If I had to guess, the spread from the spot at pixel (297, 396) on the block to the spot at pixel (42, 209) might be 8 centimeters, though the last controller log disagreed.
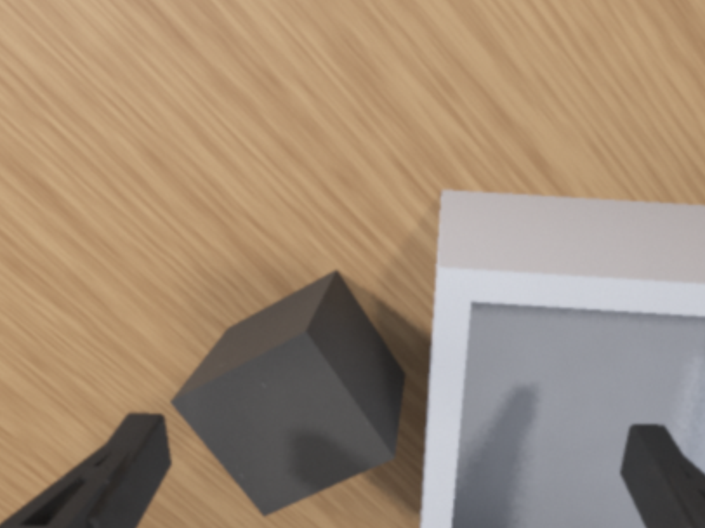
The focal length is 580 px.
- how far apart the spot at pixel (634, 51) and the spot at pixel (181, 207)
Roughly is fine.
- Roughly 13 centimeters in a straight line.
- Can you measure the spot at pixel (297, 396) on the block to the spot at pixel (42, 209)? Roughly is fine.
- It's about 10 centimeters.
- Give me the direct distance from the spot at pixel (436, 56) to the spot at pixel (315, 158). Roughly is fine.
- About 4 centimeters apart.
